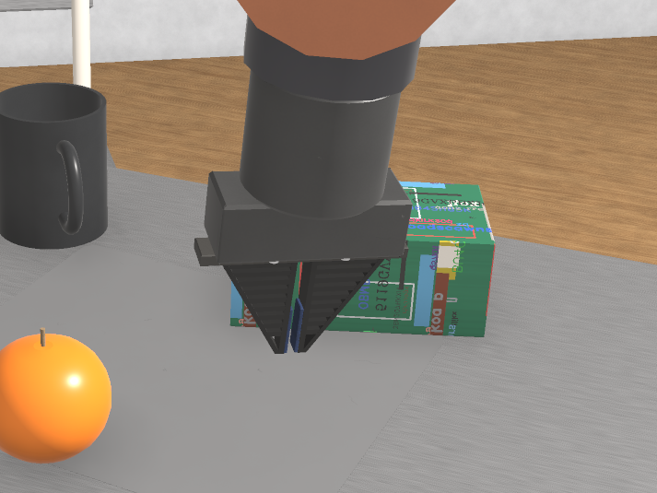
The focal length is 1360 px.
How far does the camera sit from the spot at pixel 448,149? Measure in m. 3.43
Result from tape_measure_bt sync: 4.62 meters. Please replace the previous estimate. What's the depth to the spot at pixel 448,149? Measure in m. 4.62
